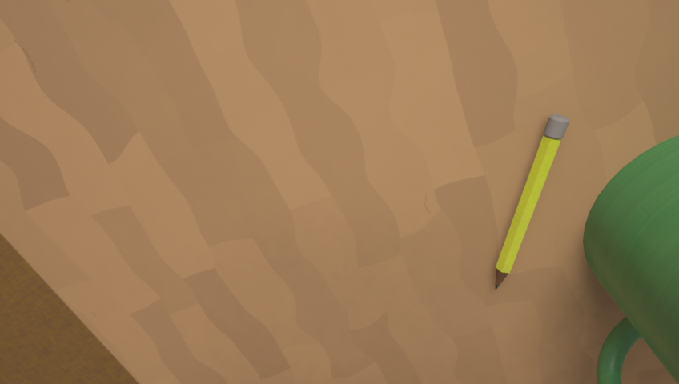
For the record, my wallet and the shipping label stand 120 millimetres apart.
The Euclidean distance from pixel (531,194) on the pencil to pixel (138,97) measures 168 millimetres.
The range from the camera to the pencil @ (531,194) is 179 millimetres.
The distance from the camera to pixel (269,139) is 182 millimetres.
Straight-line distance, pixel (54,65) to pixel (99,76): 18 millimetres.
